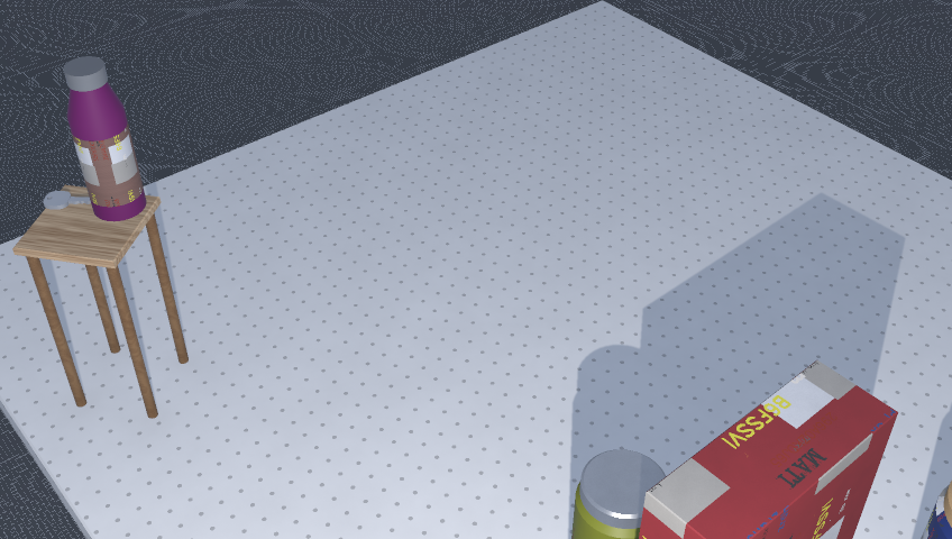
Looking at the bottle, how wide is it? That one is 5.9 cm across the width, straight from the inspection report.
5.9 cm.

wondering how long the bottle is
18.9 cm.

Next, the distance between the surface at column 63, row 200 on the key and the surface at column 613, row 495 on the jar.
72 cm.

